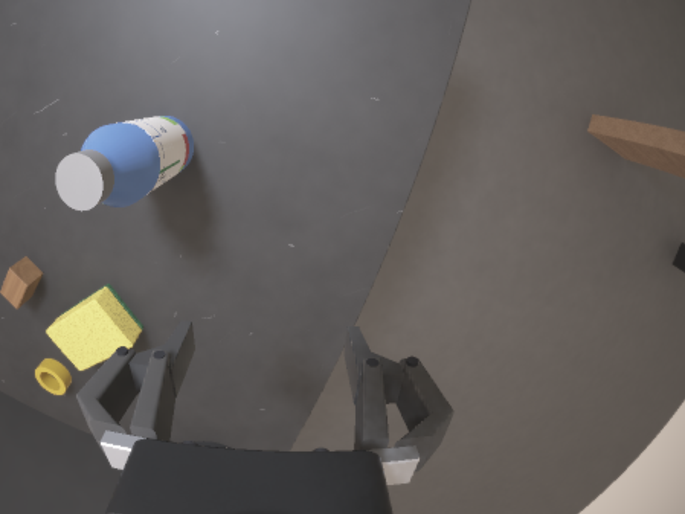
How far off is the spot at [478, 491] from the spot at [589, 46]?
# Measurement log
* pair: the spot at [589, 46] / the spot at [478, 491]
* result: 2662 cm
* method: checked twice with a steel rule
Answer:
2662 cm can't be right. It looks like about 2662 mm.
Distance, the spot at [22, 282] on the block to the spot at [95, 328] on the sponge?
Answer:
96 mm
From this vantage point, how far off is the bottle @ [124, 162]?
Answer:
164 mm
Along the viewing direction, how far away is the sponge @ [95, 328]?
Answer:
291 mm
